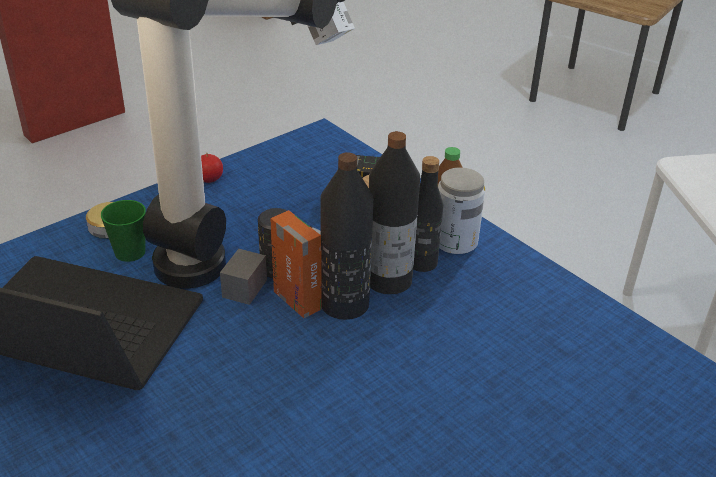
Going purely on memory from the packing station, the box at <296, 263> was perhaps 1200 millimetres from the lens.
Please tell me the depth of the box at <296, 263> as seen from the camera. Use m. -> 1.47 m
